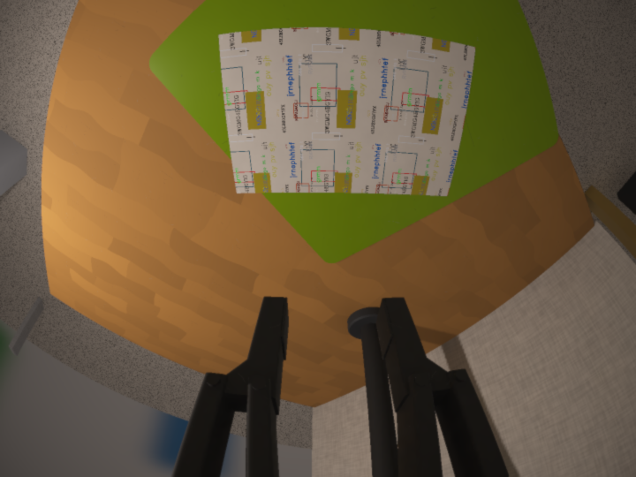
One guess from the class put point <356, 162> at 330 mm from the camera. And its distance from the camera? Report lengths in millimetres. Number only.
354
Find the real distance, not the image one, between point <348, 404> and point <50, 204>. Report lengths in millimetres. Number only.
930
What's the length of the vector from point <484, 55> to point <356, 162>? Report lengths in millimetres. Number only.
218
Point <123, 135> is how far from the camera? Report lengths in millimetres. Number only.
320
